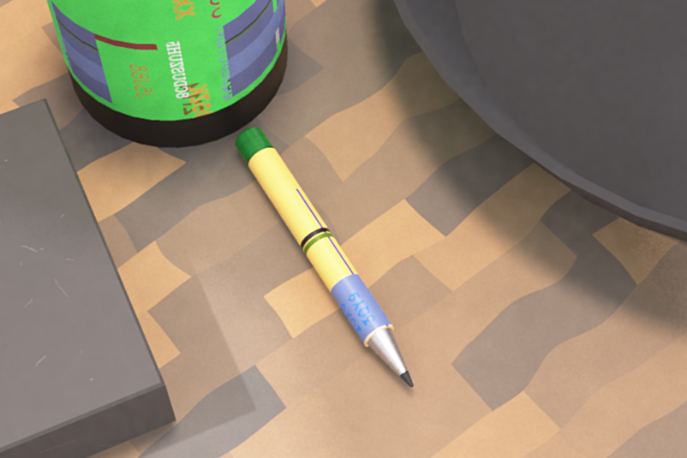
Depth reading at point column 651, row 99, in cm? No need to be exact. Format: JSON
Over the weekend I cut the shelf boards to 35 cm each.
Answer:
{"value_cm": 42}
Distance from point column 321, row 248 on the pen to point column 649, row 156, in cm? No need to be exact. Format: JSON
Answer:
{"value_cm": 10}
